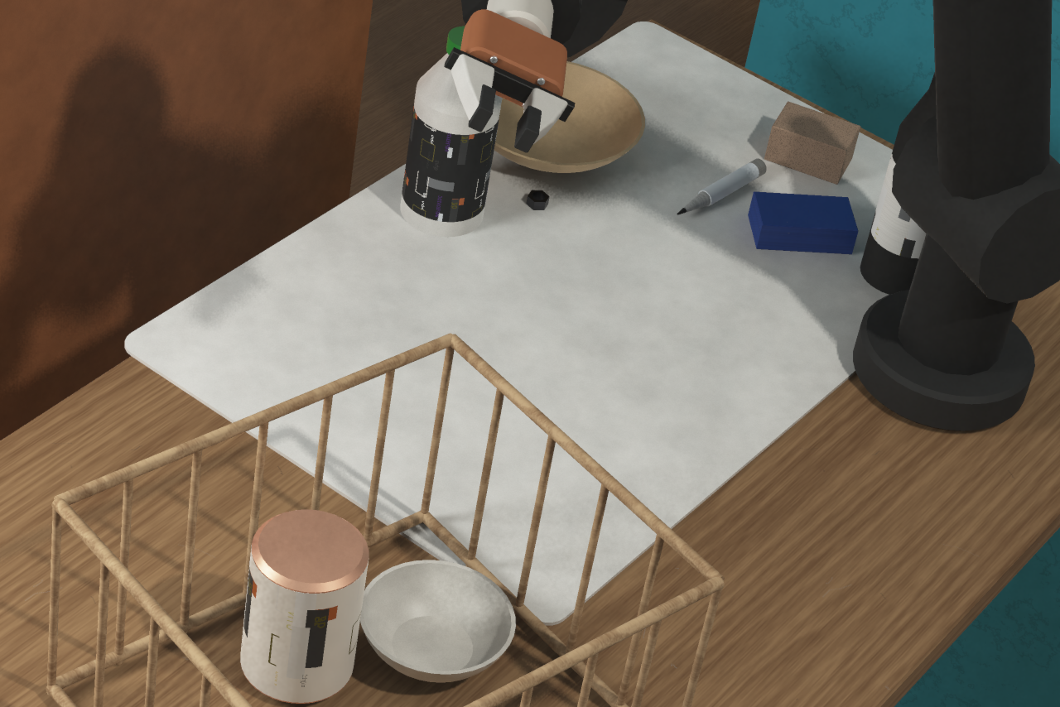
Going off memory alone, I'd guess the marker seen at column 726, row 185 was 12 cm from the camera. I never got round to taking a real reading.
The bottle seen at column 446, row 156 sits 203 cm from the camera.
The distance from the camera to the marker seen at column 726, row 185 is 217 cm.
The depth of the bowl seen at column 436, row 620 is 175 cm.
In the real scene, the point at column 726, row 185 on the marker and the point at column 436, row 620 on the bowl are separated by 57 cm, point to point.
